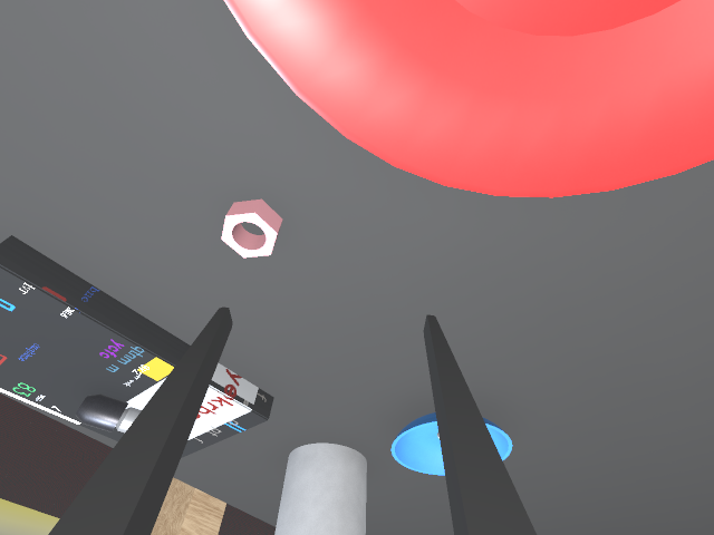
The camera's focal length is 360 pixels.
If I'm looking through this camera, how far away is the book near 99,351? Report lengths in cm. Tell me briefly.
The camera is separated from the book near 99,351 by 23.7 cm.
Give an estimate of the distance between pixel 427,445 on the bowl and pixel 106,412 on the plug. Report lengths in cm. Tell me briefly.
Pixel 427,445 on the bowl and pixel 106,412 on the plug are 25.8 cm apart.
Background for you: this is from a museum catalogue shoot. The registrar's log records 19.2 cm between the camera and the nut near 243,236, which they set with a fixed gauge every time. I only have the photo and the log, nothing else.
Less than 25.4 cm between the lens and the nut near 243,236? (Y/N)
Y
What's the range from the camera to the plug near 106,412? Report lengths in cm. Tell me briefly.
Seen from the camera, the plug near 106,412 lies at a depth of 25.7 cm.
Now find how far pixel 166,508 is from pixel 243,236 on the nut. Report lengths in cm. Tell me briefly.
Going straight from pixel 243,236 on the nut to pixel 166,508 covers 206.7 cm.
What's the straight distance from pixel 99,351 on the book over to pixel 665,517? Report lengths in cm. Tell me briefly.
Pixel 99,351 on the book and pixel 665,517 are 61 cm apart.
